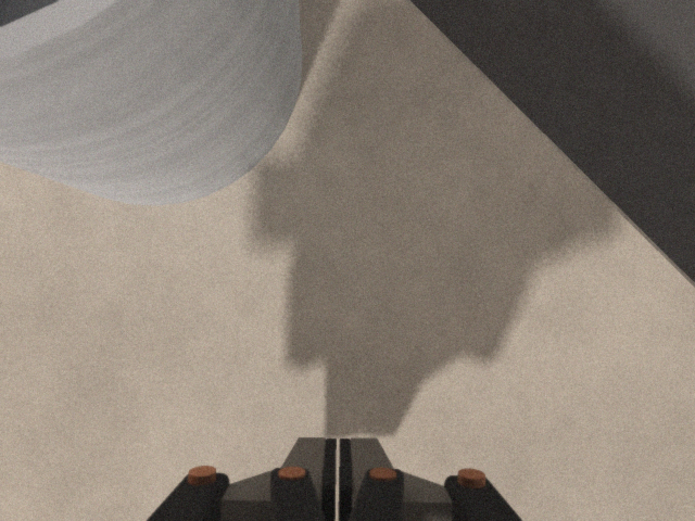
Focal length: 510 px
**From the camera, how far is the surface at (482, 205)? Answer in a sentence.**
The camera is separated from the surface at (482, 205) by 13.4 centimetres.

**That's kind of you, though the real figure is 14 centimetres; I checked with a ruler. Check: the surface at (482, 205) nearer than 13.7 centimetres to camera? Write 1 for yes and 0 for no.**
0

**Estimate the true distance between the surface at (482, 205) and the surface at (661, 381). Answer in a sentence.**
Going straight from the surface at (482, 205) to the surface at (661, 381) covers 7 centimetres.

